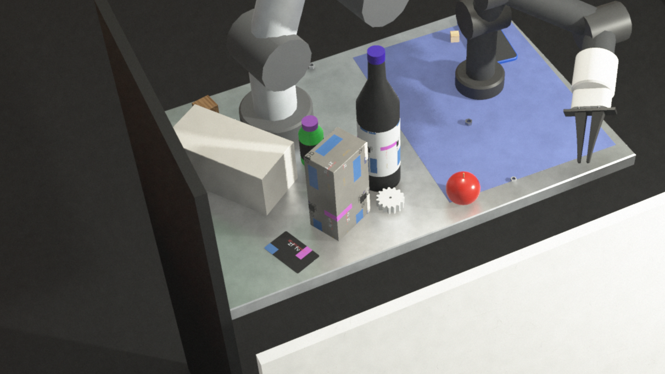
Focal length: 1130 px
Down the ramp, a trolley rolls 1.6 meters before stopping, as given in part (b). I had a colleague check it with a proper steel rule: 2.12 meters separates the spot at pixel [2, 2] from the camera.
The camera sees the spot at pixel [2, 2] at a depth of 2.12 meters.
